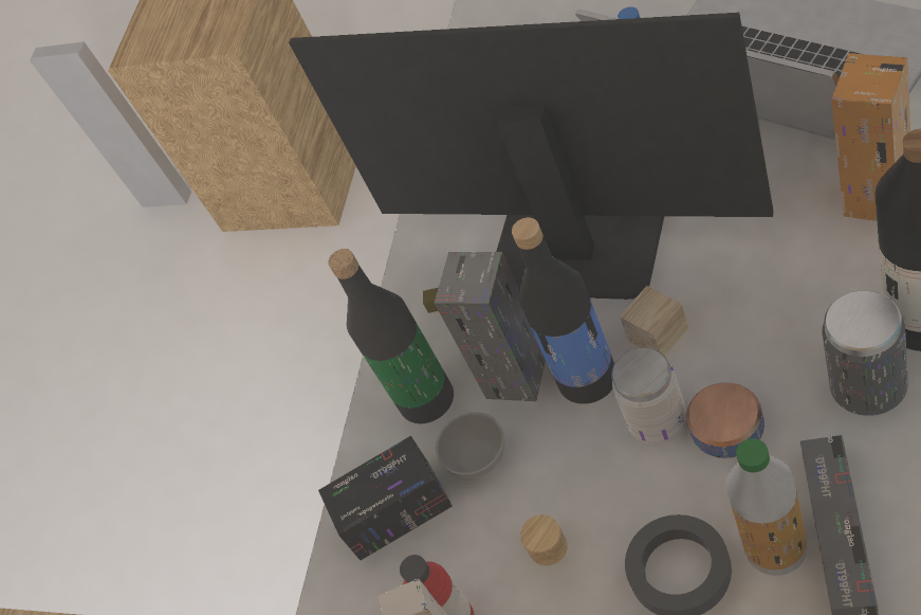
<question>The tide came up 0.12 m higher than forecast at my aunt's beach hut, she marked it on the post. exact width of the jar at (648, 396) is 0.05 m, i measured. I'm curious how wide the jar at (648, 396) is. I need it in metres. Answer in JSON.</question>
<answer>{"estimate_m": 0.05}</answer>
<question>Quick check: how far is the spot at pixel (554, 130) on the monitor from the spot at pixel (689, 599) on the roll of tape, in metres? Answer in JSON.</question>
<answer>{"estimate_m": 0.41}</answer>
